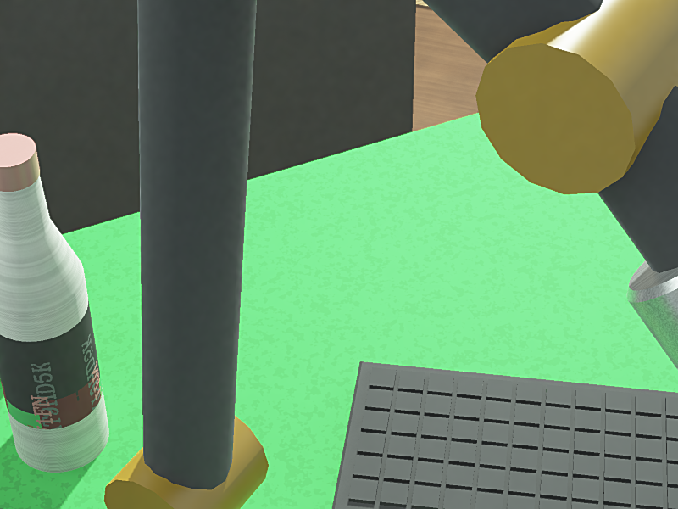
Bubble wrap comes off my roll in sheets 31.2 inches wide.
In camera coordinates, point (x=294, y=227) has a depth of 44.7 inches.
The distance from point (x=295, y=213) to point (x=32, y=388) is 11.9 inches.
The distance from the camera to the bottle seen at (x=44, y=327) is 34.5 inches.
